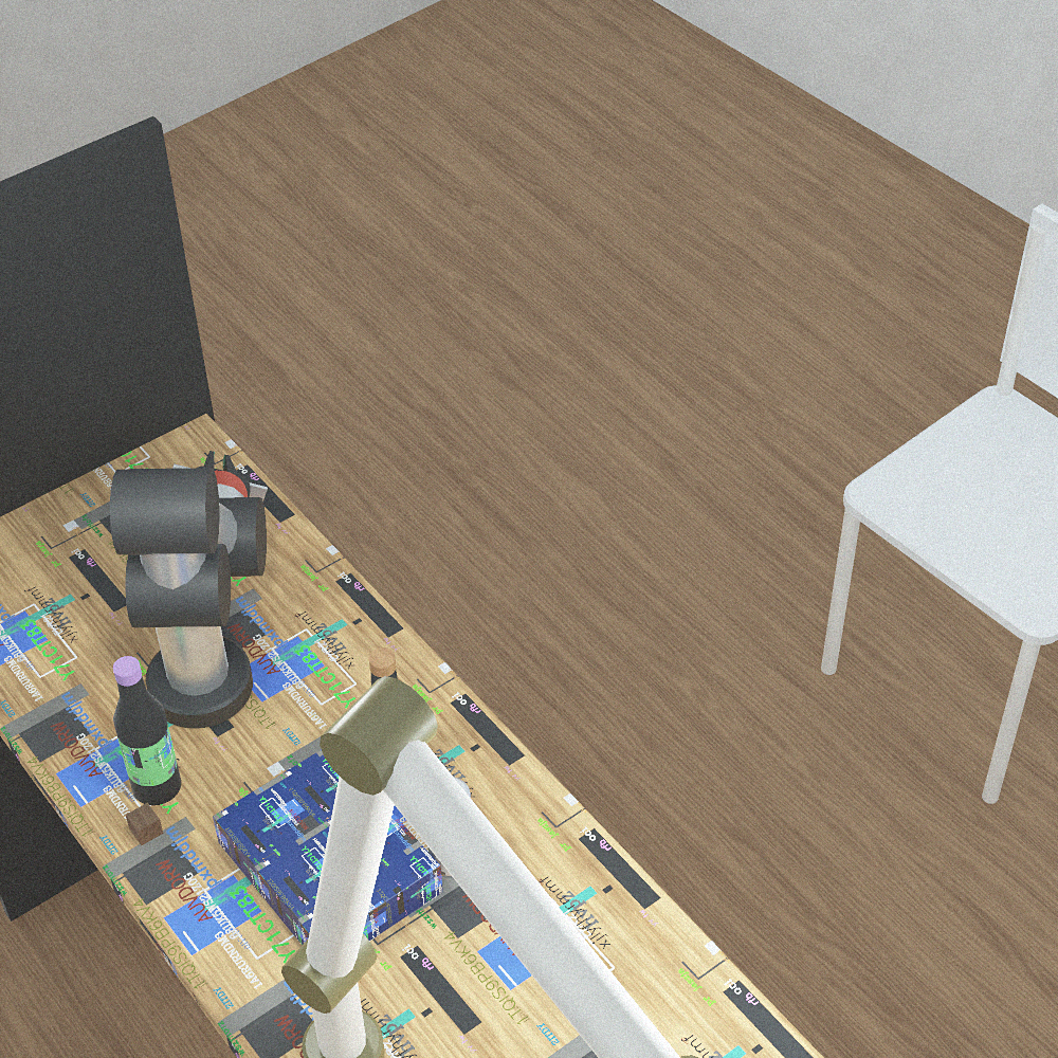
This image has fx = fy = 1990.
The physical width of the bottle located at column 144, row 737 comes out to 0.06 meters.
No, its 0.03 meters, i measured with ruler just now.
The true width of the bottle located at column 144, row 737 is 0.03 meters.
